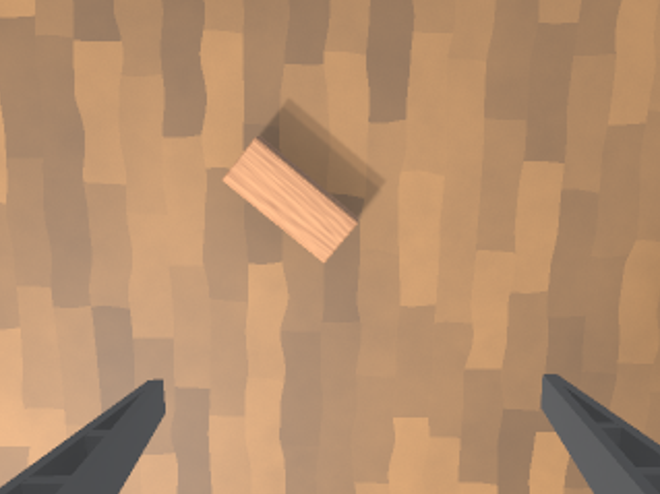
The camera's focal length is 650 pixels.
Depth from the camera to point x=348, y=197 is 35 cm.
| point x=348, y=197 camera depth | 35 cm |
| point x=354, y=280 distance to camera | 35.7 cm |
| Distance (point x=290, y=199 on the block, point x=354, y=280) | 6.2 cm |
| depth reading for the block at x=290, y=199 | 32.5 cm |
